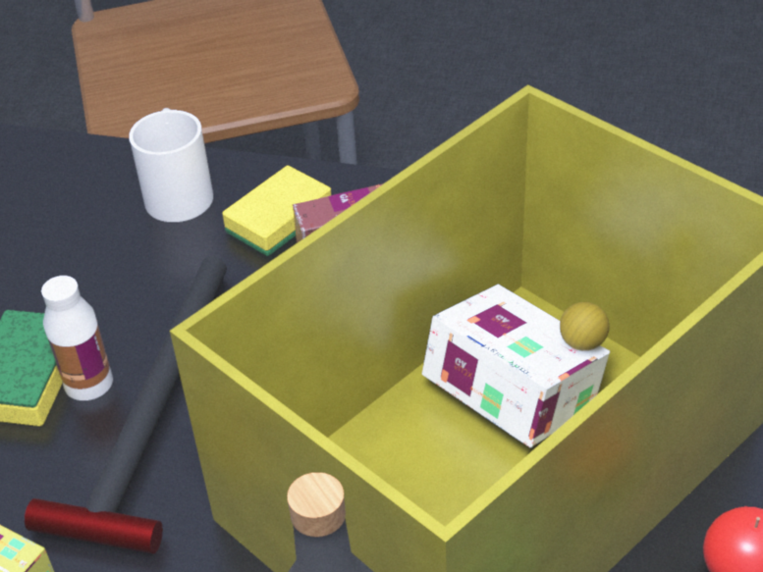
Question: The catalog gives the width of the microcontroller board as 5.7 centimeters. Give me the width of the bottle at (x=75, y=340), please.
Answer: 4.4 centimeters.

